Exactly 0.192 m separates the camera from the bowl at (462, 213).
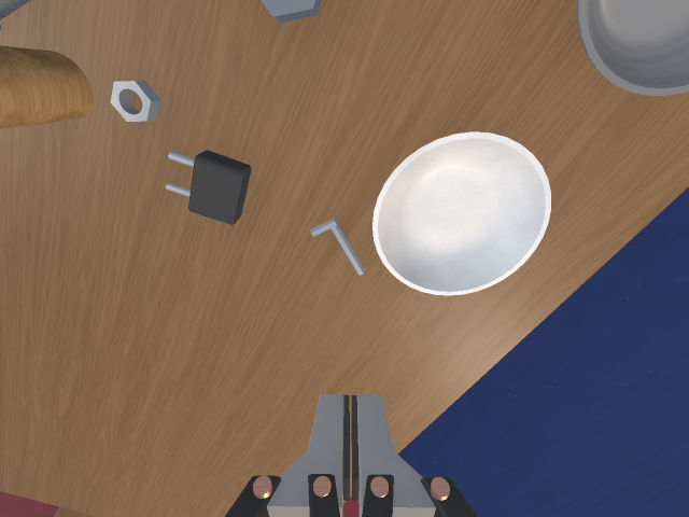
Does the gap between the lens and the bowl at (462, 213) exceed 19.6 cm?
No.

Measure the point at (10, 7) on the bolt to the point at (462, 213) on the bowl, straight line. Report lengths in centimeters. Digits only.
24.5

